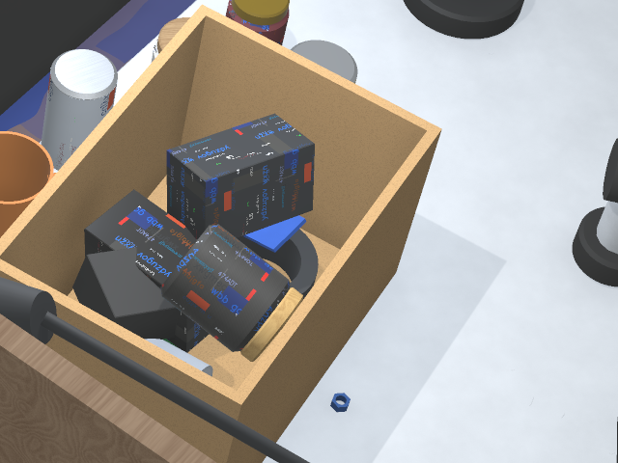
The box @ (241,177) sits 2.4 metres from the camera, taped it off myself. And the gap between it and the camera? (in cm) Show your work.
Distance = 240.0 cm (from the question)
Answer: 240.0 cm
